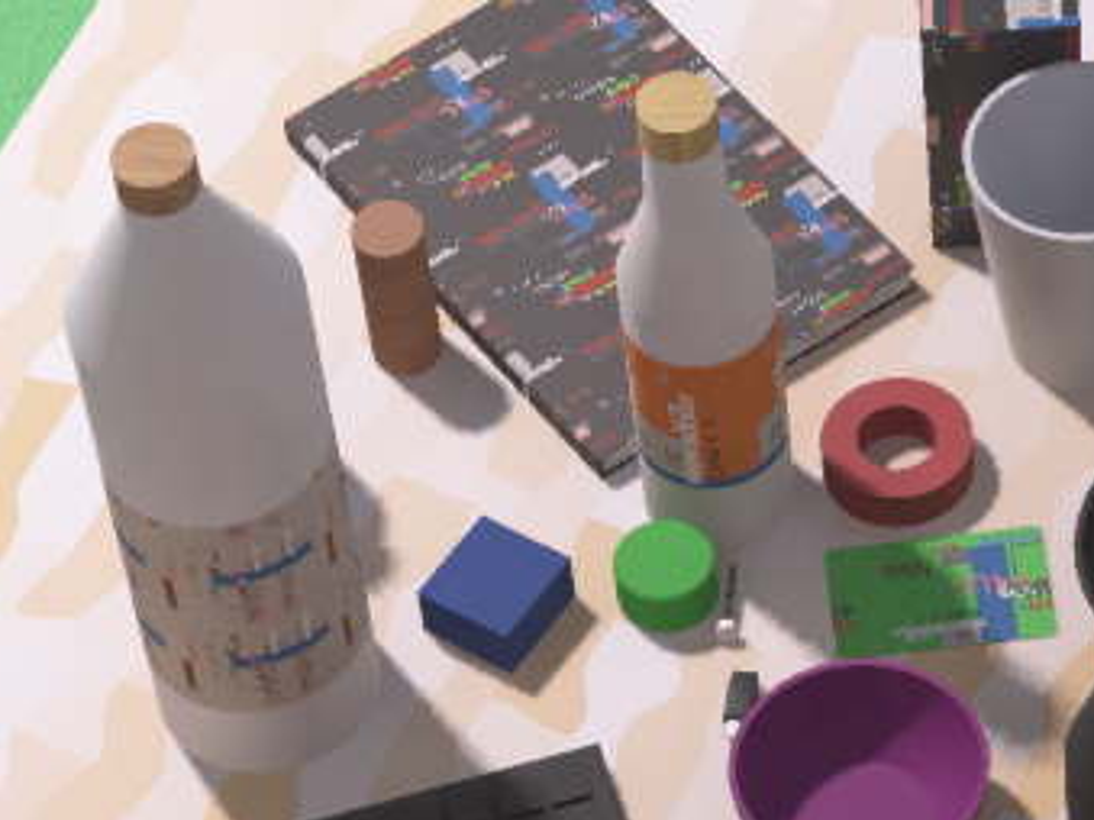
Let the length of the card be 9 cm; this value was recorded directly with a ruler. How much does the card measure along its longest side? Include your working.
Actual size ≈ 9.0 cm (from the question)
No estimate is needed, so the answer is 9.0 cm.
